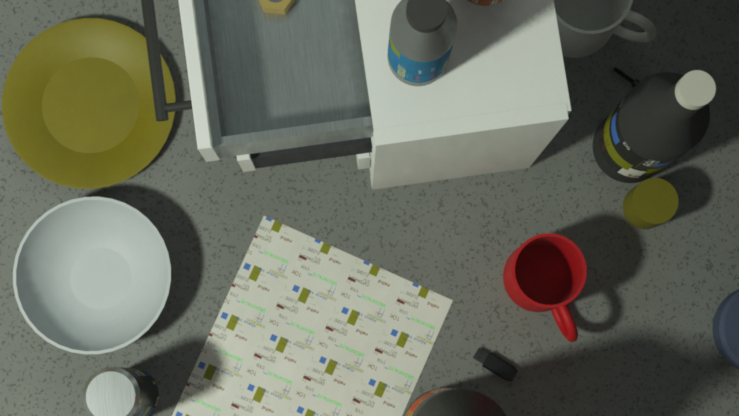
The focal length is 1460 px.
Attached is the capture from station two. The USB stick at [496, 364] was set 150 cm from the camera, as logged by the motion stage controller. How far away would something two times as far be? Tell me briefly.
Going by the figure you gave, it's 300 cm.
